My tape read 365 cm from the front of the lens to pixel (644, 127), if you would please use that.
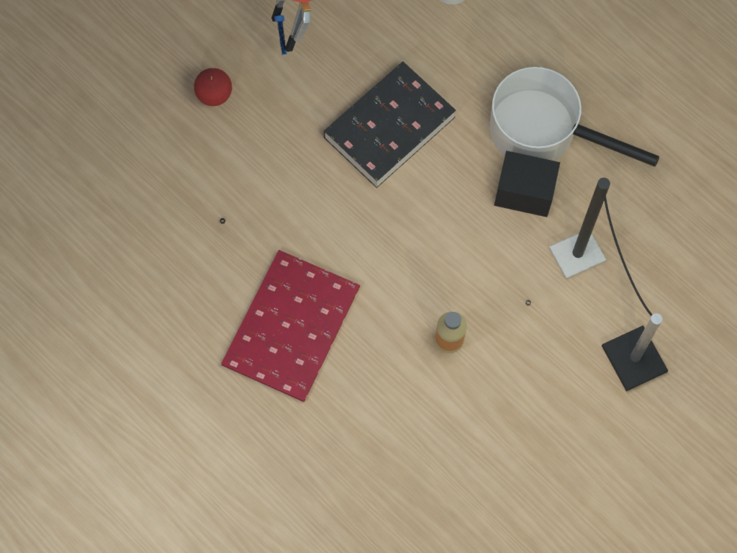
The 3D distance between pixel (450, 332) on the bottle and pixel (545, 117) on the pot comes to 56 cm.
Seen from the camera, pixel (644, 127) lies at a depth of 365 cm.
